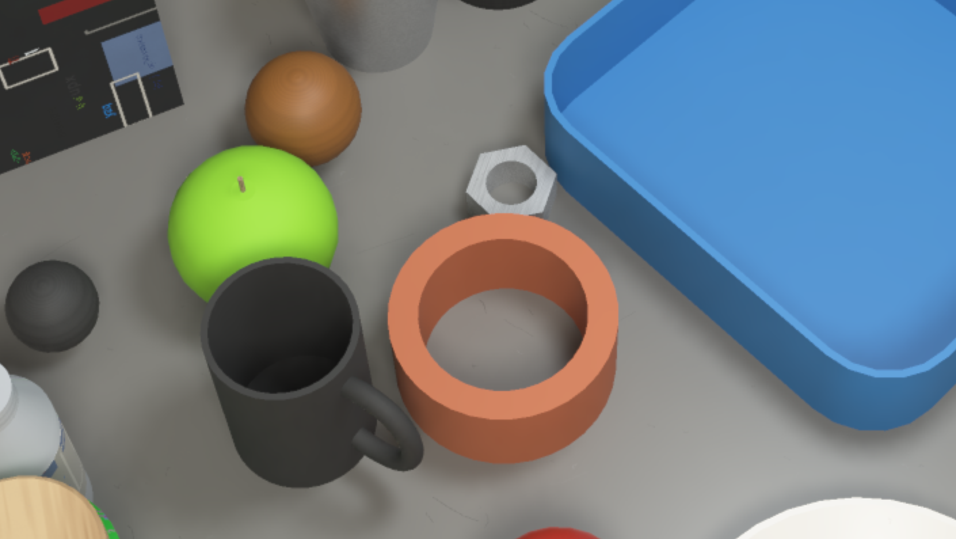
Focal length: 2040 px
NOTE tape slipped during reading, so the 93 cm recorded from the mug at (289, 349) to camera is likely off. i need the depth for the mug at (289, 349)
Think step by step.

True size ~ 6.9 cm
Endpoints: (225, 417), (365, 350)
Apparent size = sqrt((365 - 225)**2 + (417 - 350)**2) = 155 px
Depth = focal length * true size / apparent size = 2040 * 6.9 / 155 = 90.8 cm
